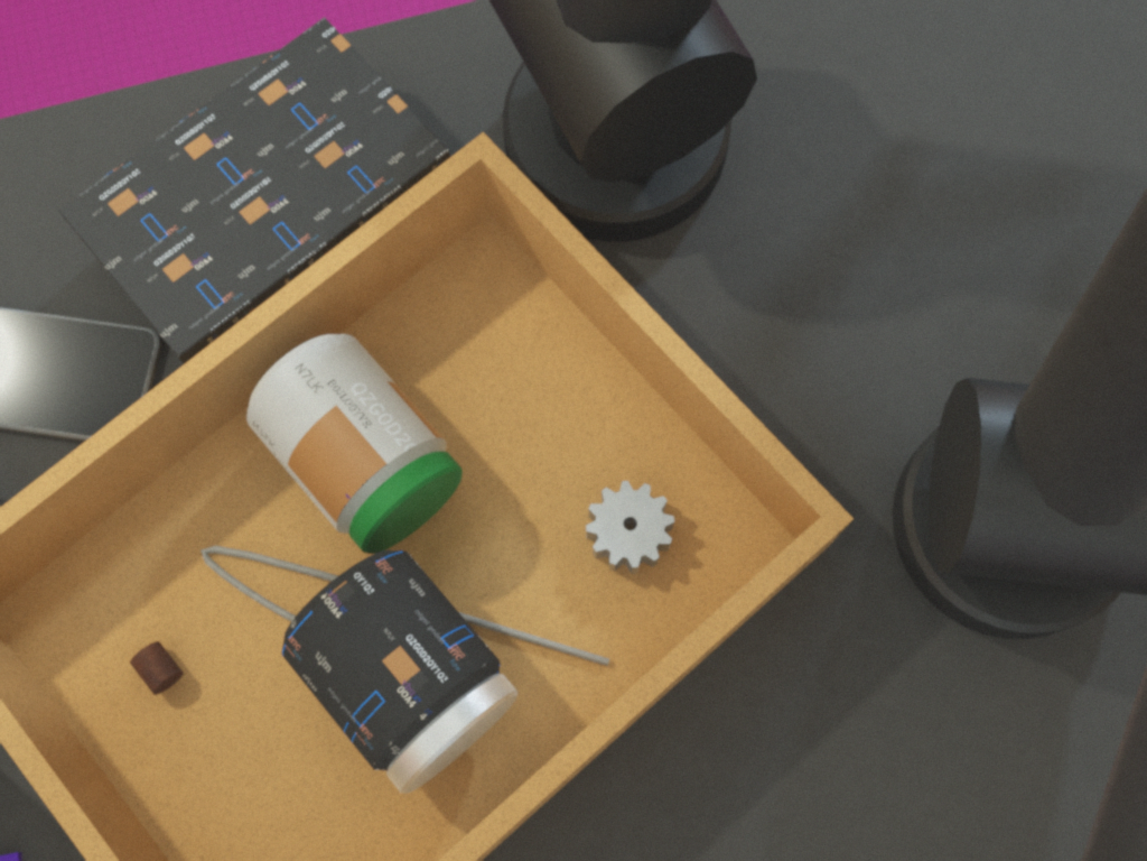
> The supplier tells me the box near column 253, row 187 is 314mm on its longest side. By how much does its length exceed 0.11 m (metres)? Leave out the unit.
0.204
